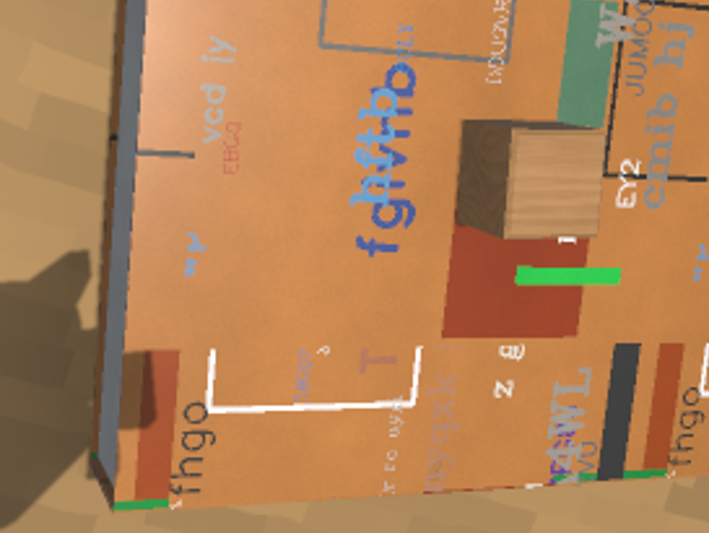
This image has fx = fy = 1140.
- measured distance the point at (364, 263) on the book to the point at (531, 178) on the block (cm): 5
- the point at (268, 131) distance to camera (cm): 27
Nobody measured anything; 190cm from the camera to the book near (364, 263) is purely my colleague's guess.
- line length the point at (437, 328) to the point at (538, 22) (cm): 8
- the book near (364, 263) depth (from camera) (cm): 29
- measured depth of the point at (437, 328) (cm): 30
